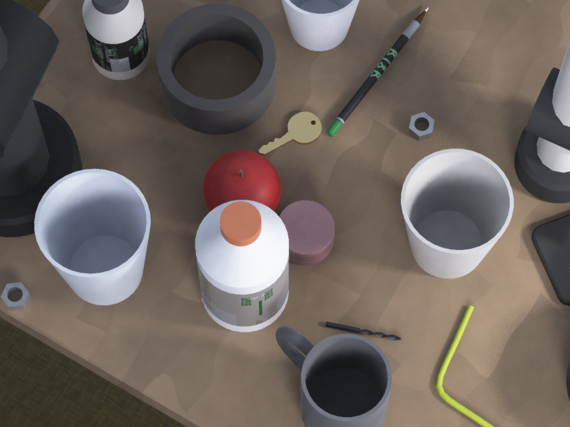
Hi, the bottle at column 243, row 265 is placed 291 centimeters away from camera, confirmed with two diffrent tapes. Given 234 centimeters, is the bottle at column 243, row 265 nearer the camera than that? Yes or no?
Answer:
No.
